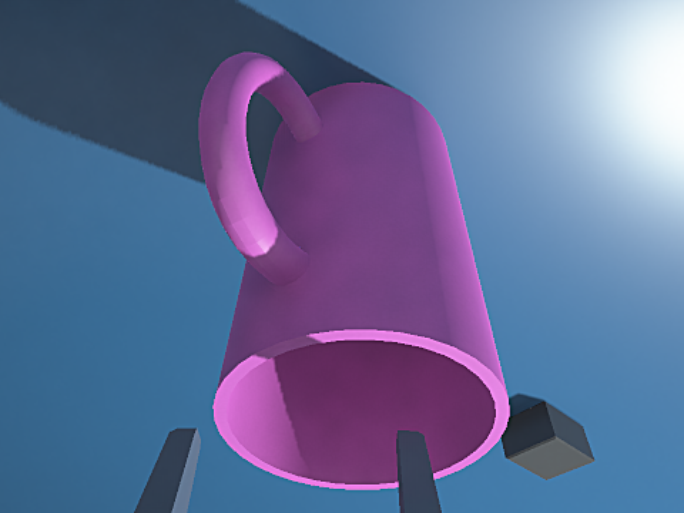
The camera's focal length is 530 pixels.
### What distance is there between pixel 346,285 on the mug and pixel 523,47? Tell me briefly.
Close to 11.4 centimeters.

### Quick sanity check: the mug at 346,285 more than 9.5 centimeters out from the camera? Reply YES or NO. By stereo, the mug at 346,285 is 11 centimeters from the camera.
YES

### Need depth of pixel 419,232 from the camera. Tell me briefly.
12.7 centimeters.

